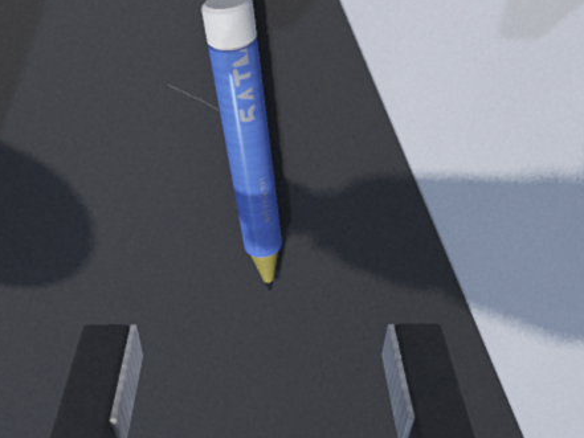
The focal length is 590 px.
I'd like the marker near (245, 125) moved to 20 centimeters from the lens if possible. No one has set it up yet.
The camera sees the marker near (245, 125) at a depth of 17 centimeters.
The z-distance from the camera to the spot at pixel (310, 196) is 20.3 centimeters.
